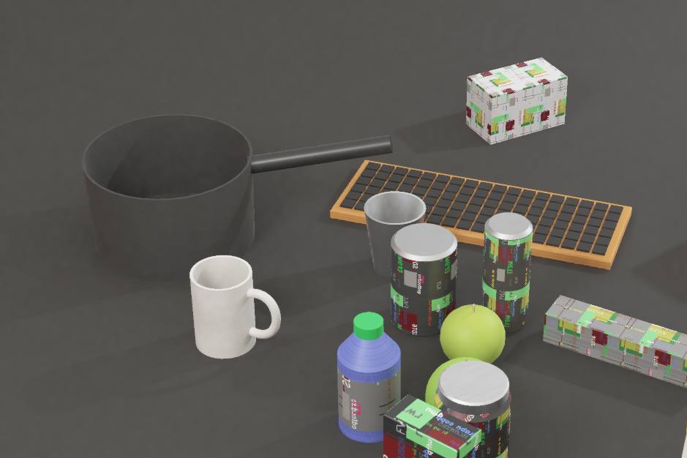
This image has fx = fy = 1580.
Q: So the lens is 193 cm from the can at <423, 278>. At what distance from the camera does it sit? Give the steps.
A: Depth = 193.0 cm (given)
There's nothing to calculate: the depth is 193.0 cm.
